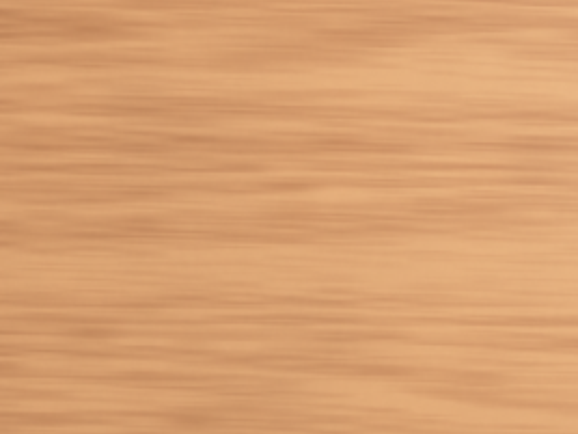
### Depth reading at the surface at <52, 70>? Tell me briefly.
242 millimetres.

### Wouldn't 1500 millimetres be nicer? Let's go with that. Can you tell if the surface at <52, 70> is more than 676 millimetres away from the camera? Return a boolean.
false

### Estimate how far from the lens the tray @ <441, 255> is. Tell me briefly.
Roughly 227 millimetres.

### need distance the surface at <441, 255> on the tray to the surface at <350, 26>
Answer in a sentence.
It comes to 63 millimetres.

